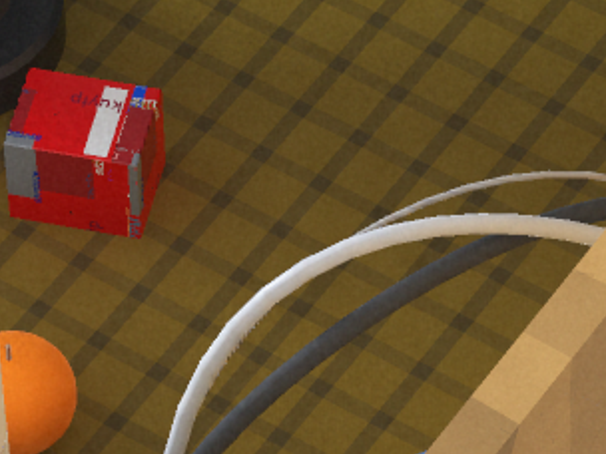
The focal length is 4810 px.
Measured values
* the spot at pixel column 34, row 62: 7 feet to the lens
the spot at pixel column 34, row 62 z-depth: 7 feet.
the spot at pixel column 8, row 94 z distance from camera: 7 feet.
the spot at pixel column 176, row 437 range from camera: 6 feet.
